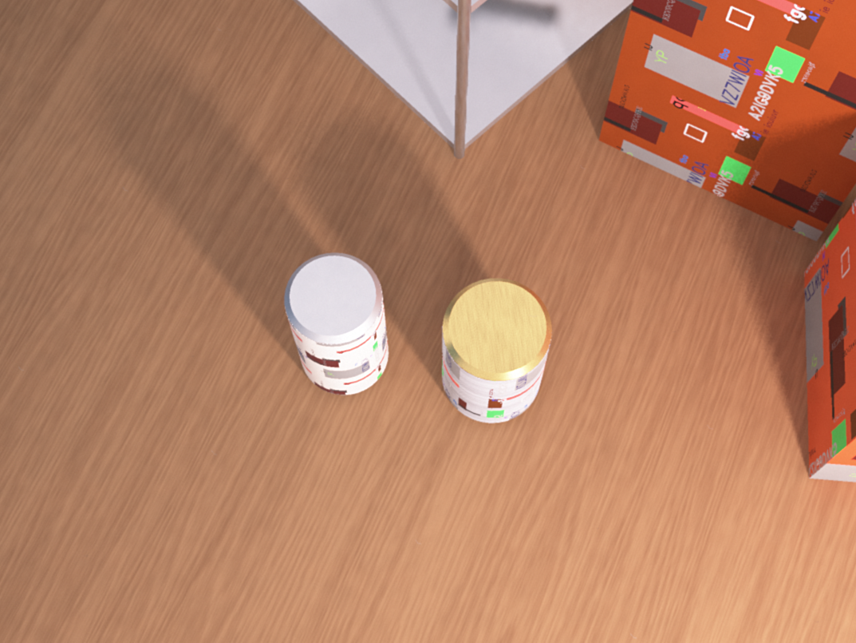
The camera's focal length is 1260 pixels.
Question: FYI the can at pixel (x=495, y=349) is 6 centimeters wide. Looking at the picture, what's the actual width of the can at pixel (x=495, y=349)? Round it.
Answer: 6 centimeters

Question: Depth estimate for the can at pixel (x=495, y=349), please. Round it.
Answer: The depth is 72 centimeters.

